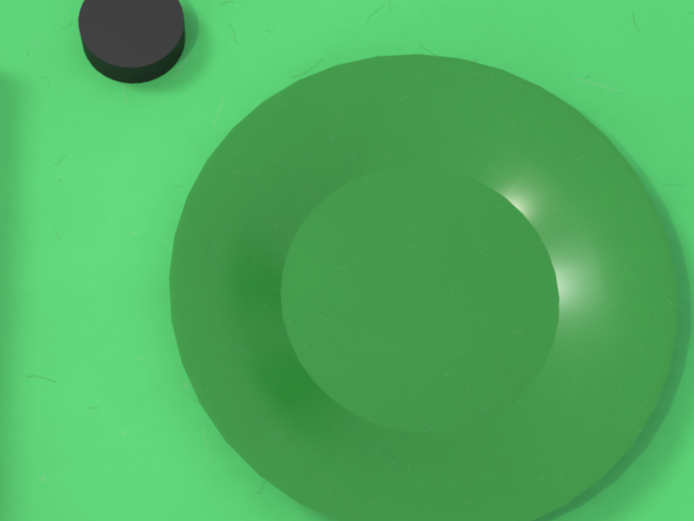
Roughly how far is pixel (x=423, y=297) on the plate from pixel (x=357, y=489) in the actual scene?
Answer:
Measured in 3D, the distance from pixel (x=423, y=297) on the plate to pixel (x=357, y=489) is 0.072 m.
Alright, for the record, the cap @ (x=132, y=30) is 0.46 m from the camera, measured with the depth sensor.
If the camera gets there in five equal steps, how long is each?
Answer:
That comes to 0.092 m.
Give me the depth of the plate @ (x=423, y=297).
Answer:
The distance between the lens and the plate @ (x=423, y=297) is 0.444 m.
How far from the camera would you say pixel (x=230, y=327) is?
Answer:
Relative to the camera, pixel (x=230, y=327) sits at a depth of 0.427 m.
